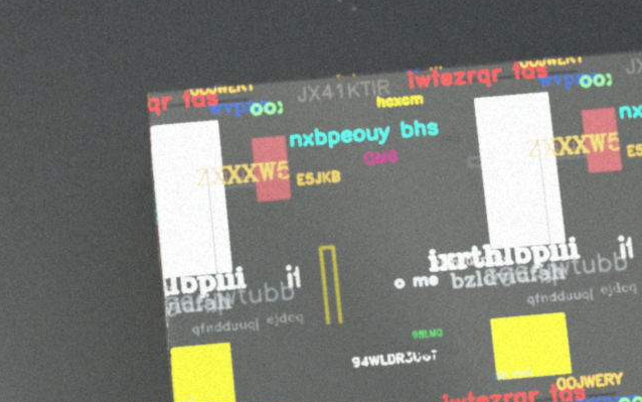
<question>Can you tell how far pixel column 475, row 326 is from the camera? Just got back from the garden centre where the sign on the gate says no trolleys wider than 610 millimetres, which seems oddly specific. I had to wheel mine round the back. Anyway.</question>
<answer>In camera coordinates, pixel column 475, row 326 has a depth of 791 millimetres.</answer>
